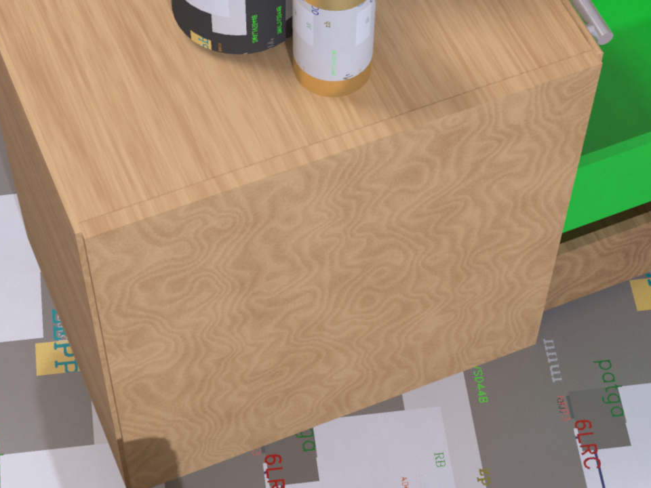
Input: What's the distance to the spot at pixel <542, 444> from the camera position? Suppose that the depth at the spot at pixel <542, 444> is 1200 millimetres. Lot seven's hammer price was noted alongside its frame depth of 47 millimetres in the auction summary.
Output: 1200 millimetres.
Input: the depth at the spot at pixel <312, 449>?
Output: 1196 millimetres.
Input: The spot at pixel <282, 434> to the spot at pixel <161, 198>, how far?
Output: 323 millimetres.
